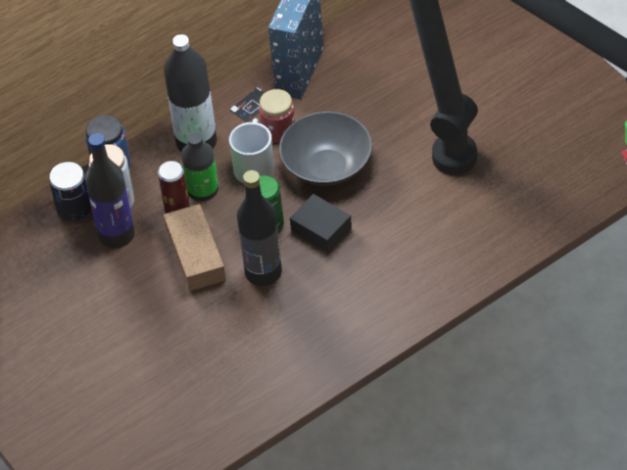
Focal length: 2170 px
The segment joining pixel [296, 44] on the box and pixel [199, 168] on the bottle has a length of 0.34 m.
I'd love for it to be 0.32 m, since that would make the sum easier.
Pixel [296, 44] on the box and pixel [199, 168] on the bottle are 0.34 m apart.
